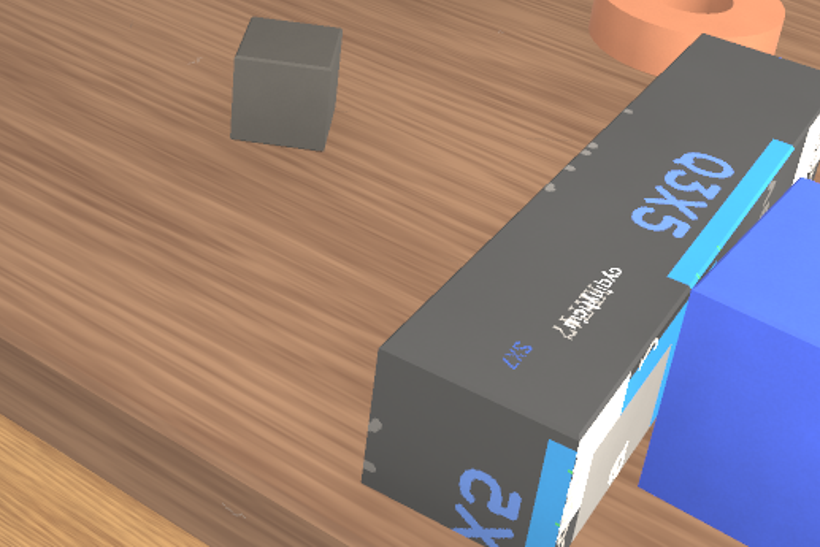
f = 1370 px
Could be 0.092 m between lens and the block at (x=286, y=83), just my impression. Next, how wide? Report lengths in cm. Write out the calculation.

Distance from the camera ~ 41.9 cm
Opposite edges: (234, 76), (336, 90)
Apparent span = sqrt((336 - 234)**2 + (90 - 76)**2) = 103 px
Actual span = distance from the camera * apparent span / focal length = 41.9 * 103 / 1370 = 3.2 cm
